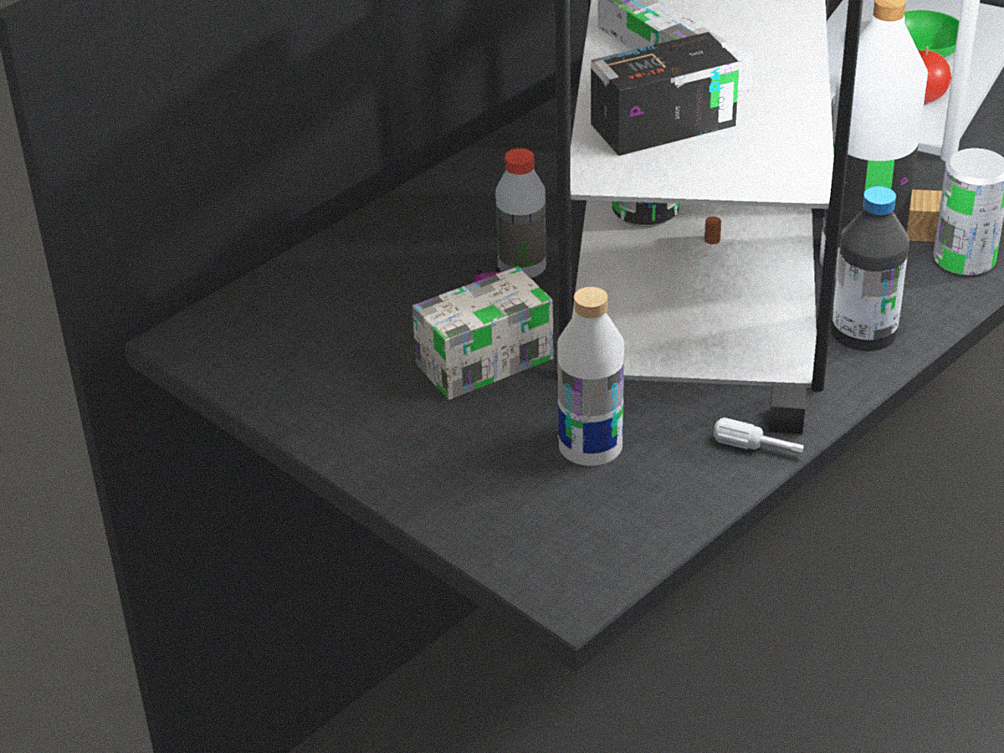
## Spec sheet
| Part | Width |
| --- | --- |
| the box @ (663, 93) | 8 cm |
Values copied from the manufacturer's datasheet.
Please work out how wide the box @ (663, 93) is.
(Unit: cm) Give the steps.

Real size = 8.0 cm (from the question)
No estimate is needed, so the answer is 8.0 cm.
